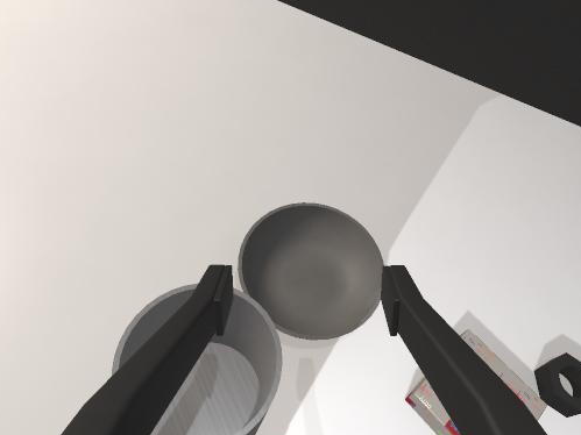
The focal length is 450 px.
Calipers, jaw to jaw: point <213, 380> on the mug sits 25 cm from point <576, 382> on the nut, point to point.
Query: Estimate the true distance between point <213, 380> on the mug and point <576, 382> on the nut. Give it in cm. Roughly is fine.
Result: 25 cm
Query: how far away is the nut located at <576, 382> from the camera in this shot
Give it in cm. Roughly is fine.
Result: 32 cm.
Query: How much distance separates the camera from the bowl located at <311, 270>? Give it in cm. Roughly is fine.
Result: The depth is 34 cm.
